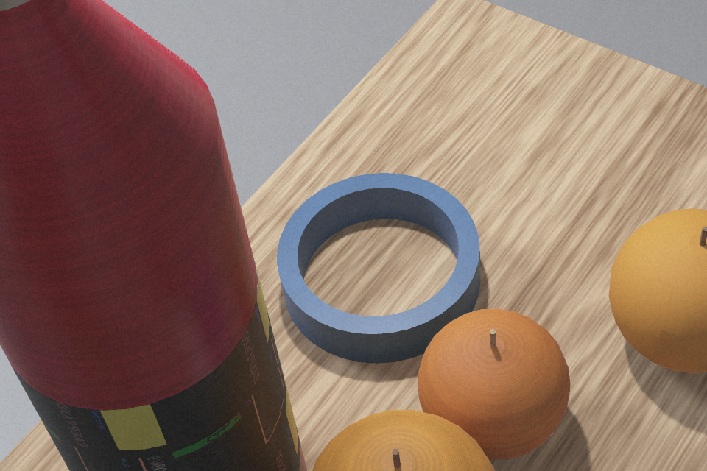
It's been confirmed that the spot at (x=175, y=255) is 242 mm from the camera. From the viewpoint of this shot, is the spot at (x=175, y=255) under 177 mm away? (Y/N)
N.

